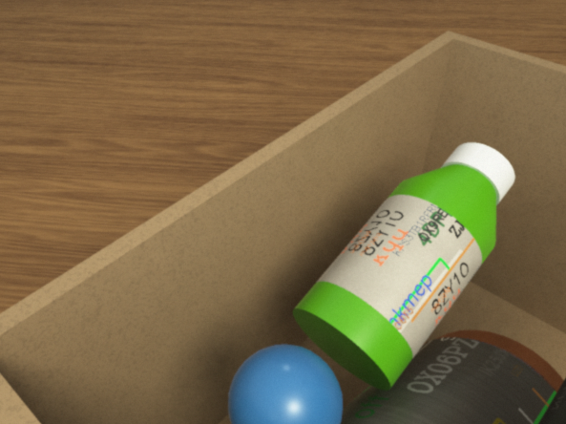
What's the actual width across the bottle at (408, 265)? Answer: about 47 millimeters
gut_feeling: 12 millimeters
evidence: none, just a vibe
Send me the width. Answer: about 47 millimeters
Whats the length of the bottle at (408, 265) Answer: about 115 millimeters
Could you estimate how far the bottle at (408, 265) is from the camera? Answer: about 206 millimeters
